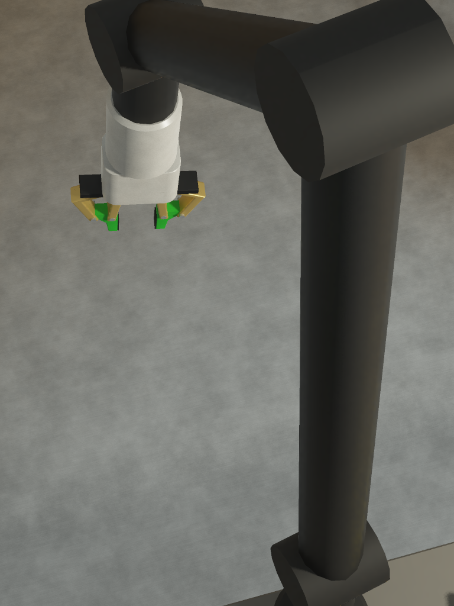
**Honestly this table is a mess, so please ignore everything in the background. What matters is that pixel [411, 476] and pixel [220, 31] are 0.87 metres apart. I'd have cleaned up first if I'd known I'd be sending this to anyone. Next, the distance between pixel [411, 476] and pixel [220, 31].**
0.87 metres

